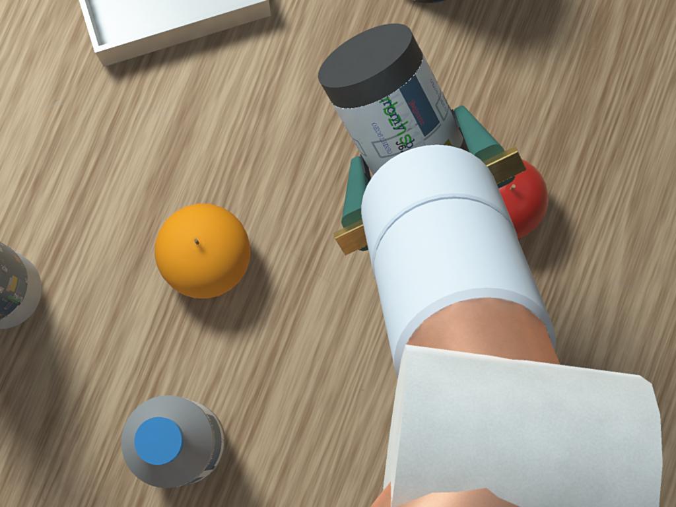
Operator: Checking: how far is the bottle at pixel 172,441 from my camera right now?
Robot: It's 72.2 cm away.
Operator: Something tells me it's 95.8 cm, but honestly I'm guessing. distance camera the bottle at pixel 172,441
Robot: About 72.2 cm.
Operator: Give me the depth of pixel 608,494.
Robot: Roughly 41 cm from the viewpoint.
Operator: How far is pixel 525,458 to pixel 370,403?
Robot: 44.8 cm
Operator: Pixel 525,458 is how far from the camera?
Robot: It's roughly 41.2 cm from the lens.
